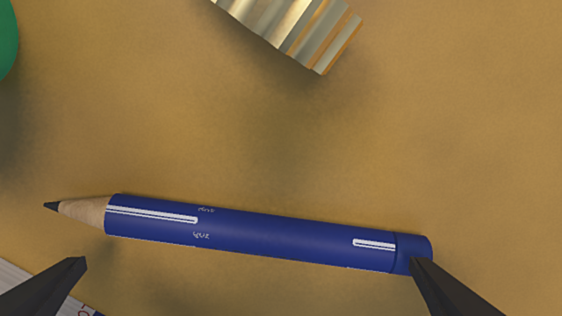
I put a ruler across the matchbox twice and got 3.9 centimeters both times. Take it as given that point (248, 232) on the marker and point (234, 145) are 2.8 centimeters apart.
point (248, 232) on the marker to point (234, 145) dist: 2.8 centimeters
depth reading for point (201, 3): 11.2 centimeters
